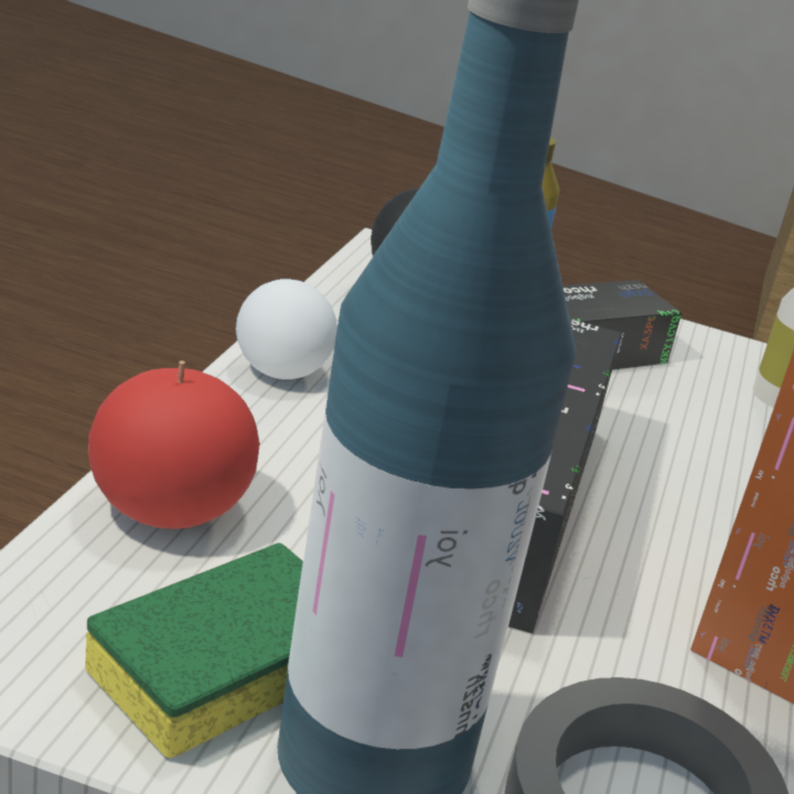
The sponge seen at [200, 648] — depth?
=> 46.9 cm
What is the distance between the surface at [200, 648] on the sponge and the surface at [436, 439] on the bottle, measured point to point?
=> 16.4 cm
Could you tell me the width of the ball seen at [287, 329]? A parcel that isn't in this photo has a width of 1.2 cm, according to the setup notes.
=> 5.5 cm
